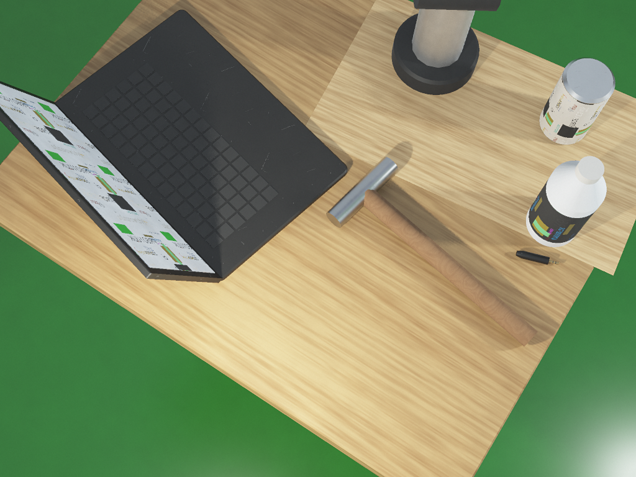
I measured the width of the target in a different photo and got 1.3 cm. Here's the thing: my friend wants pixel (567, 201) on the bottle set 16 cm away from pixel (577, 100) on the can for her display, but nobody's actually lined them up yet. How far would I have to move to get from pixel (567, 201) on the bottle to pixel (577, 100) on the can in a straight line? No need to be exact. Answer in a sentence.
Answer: In the real scene, pixel (567, 201) on the bottle and pixel (577, 100) on the can are separated by 14 cm, point to point.
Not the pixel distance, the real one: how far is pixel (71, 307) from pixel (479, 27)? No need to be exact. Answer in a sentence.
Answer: As the crow flies, pixel (71, 307) to pixel (479, 27) is 119 cm.
